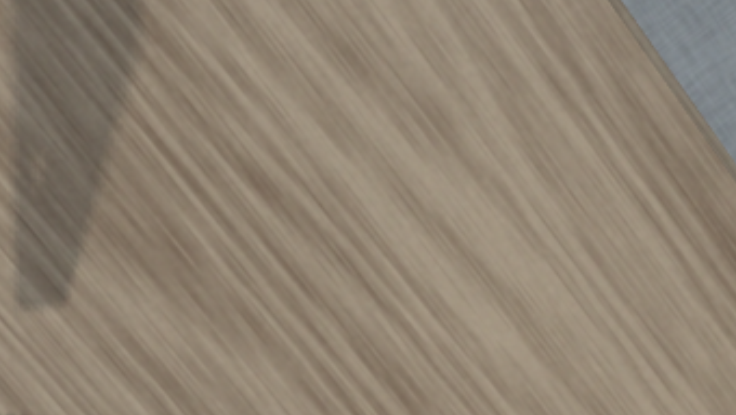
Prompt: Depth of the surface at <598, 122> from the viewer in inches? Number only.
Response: 6.4

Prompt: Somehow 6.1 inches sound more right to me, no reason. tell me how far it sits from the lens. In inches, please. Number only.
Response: 6.4

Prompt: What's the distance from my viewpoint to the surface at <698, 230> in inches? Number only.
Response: 6.5

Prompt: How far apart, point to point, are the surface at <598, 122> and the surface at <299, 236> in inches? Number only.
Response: 1.7

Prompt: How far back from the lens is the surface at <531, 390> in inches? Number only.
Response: 6.5

